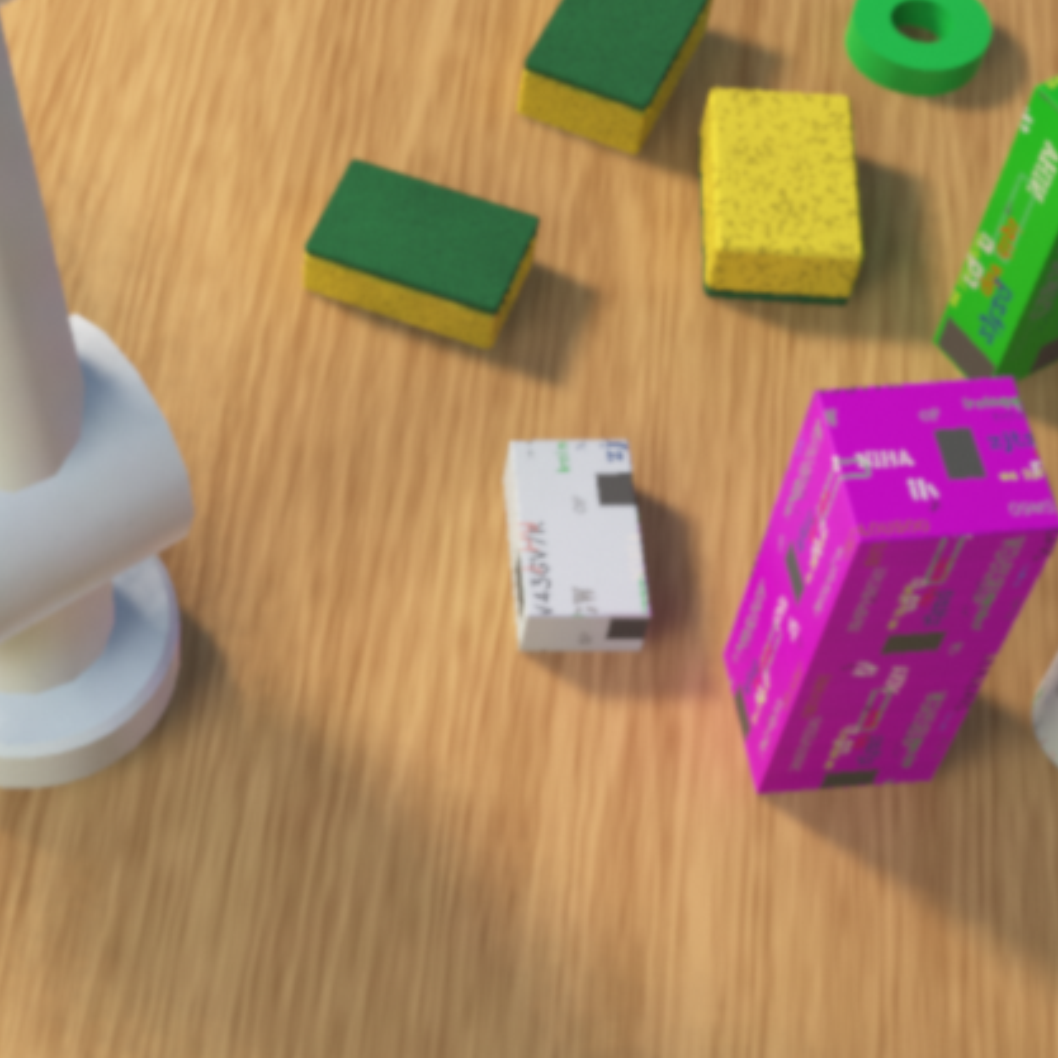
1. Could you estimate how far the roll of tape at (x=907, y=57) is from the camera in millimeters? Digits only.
1220
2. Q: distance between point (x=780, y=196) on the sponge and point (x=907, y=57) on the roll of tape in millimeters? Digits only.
139
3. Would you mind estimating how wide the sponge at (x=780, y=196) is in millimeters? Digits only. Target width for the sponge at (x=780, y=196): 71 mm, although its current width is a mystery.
74
